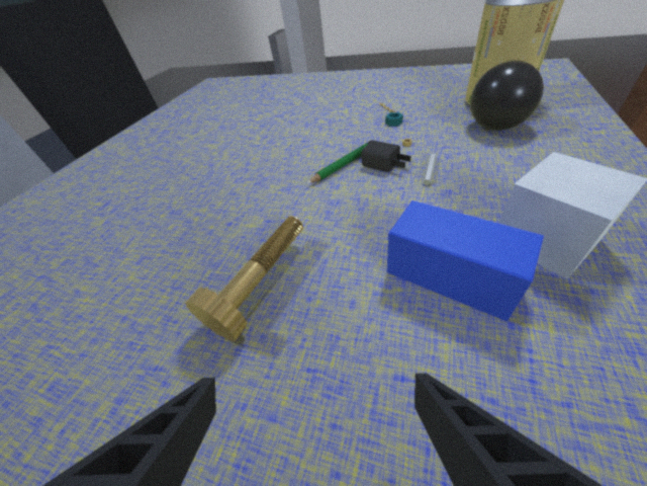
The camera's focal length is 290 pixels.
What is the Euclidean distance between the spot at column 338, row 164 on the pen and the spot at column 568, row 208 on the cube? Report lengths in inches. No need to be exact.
Around 8 in.

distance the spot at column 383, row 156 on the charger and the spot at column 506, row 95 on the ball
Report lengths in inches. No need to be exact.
Around 5 in.

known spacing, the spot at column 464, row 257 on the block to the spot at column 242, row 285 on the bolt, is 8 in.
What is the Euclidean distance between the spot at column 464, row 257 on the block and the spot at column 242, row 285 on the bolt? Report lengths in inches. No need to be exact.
8 in.

